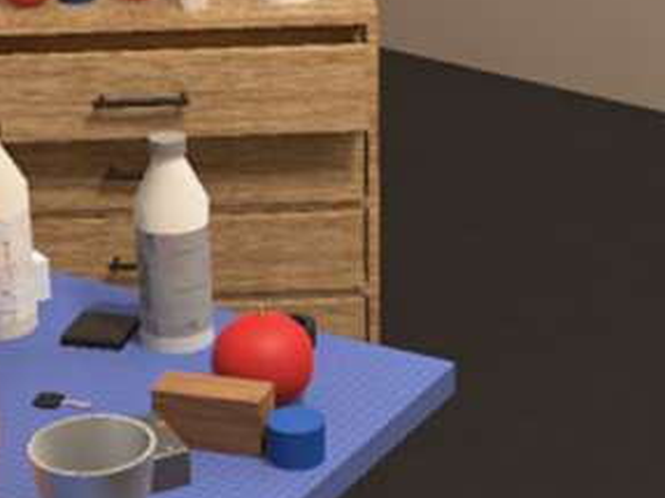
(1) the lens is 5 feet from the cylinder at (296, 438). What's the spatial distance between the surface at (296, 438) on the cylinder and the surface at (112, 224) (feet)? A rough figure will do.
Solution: 5
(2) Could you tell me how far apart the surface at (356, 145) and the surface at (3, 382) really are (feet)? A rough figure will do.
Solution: 4
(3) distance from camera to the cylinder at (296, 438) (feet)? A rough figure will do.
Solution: 5
